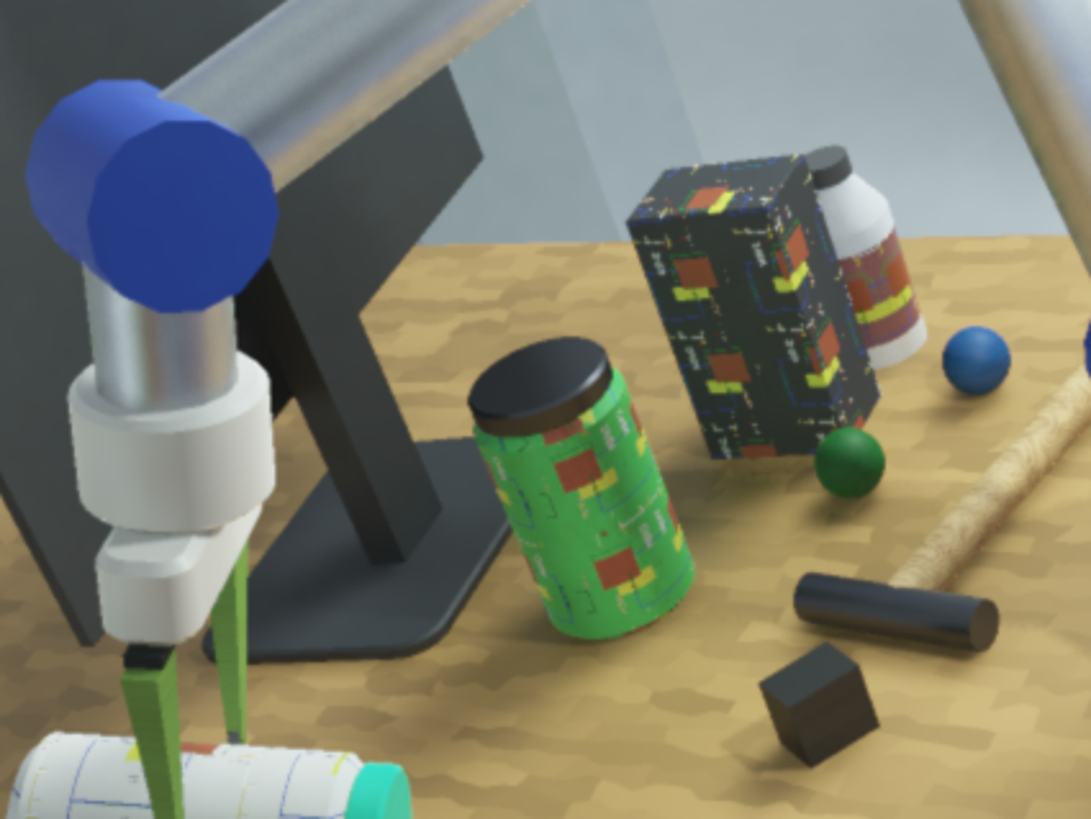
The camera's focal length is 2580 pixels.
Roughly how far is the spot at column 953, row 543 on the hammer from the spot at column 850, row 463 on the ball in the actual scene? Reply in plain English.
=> My estimate is 0.1 meters.
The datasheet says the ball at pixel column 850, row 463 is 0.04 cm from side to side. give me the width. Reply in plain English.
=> It looks closer to 0.04 meters, so I'd double-check that 0.04 cm.
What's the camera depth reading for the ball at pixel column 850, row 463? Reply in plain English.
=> About 1.42 meters.
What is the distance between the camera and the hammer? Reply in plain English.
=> That's 1.34 meters.
